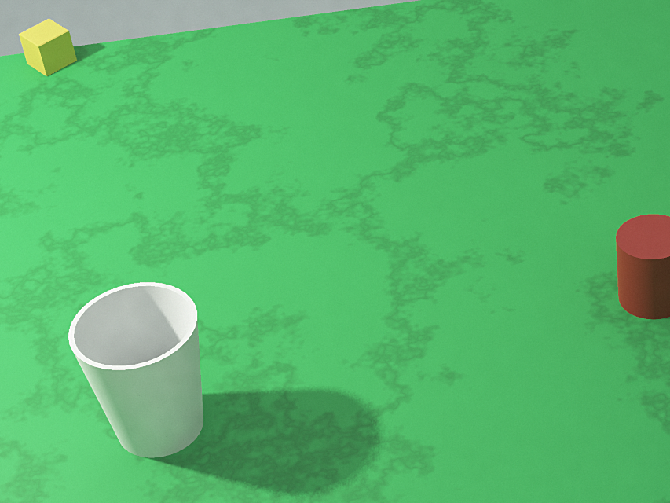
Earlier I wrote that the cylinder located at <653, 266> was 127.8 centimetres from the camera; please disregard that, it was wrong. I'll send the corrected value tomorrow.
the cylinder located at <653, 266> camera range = 102.8 centimetres
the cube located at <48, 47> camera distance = 134.5 centimetres
